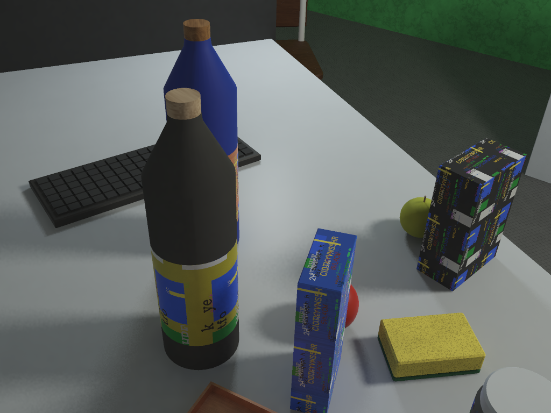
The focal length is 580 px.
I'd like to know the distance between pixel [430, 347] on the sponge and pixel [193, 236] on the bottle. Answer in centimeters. 29.6
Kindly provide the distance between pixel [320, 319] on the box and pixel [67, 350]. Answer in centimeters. 32
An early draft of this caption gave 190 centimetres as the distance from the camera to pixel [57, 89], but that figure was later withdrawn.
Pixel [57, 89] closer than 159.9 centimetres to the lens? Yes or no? Yes.
